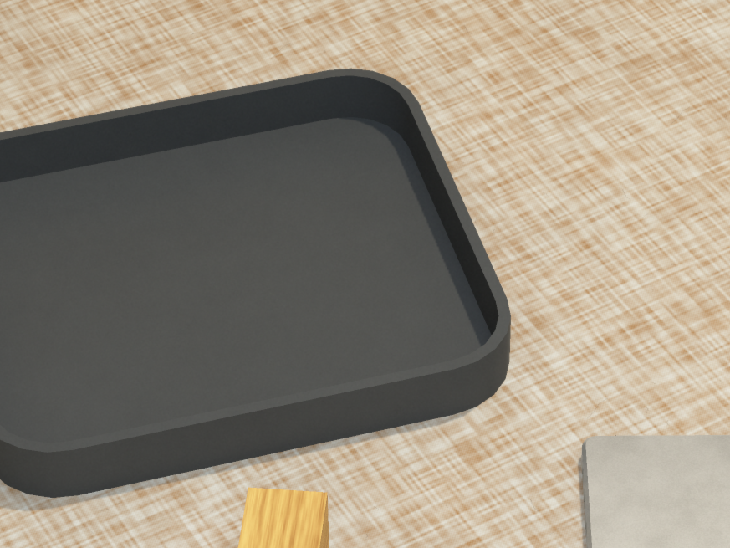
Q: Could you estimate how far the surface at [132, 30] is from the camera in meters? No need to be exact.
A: 1.9 meters.
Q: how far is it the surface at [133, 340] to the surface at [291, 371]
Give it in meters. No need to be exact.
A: 0.1 meters.
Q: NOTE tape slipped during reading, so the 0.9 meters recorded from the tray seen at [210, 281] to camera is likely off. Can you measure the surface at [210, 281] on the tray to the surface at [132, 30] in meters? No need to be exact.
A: 0.2 meters.
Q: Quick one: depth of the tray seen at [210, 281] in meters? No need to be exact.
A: 1.7 meters.
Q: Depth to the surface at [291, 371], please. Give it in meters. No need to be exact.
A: 1.6 meters.
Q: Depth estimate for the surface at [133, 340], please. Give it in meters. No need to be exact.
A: 1.7 meters.
